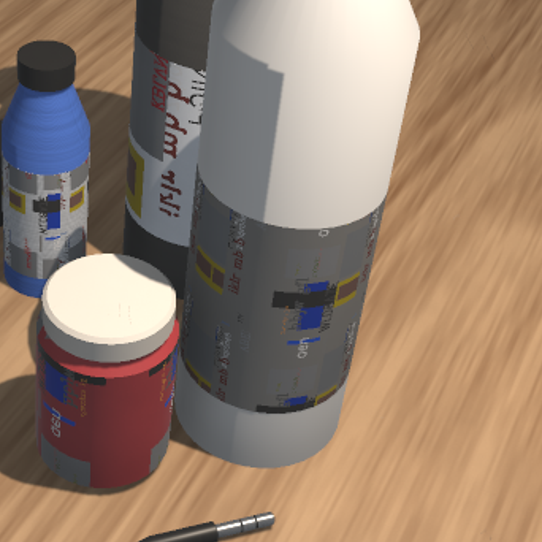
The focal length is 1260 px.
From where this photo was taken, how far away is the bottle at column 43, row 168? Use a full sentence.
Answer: Seen from the camera, the bottle at column 43, row 168 lies at a depth of 0.66 metres.
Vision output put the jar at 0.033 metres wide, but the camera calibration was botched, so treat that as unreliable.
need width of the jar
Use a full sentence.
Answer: Edge to edge, the jar spans 0.063 metres.
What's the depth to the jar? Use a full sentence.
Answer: Along the camera's viewing axis, the jar is 0.559 metres out.
